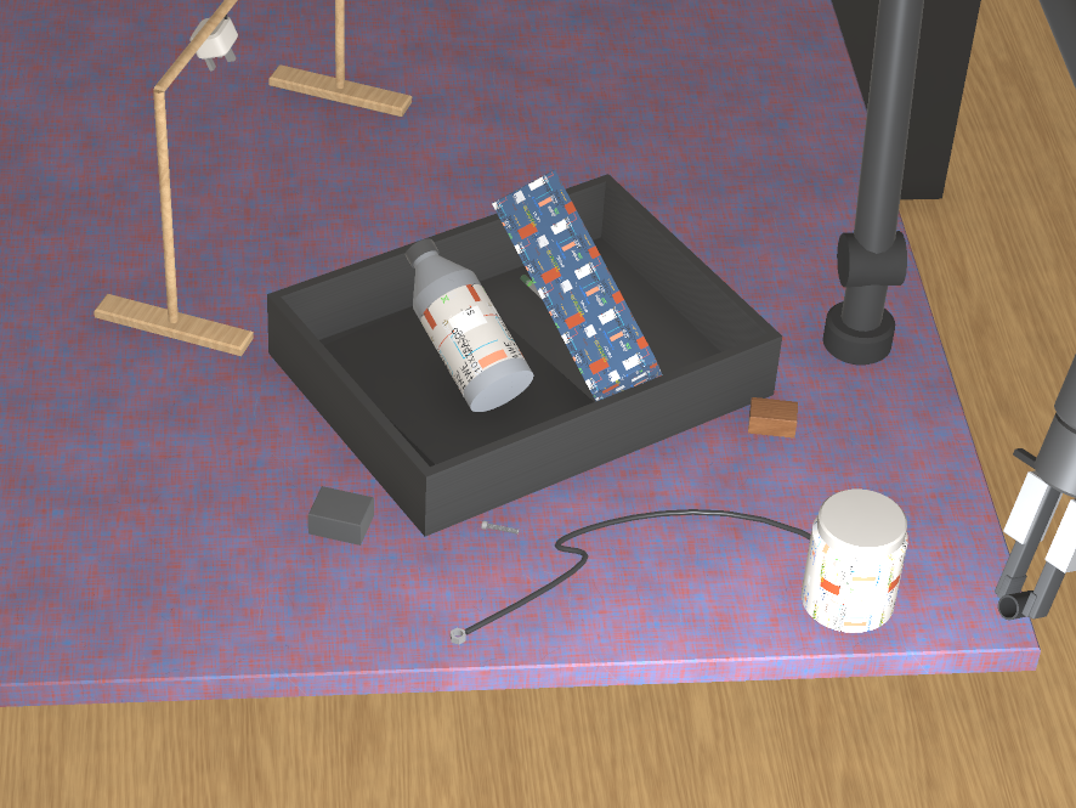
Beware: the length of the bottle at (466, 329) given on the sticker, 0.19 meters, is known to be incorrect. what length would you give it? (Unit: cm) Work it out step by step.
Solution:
Depth ~ 244.1 cm
Opposite edges: (415, 243), (508, 401)
Span in pixels = sqrt((508 - 415)**2 + (401 - 243)**2) = 183 px
Focal length ~ 2570 px
Physical span = depth * span in pixels / focal length = 244.1 * 183 / 2570 = 17.4 cm
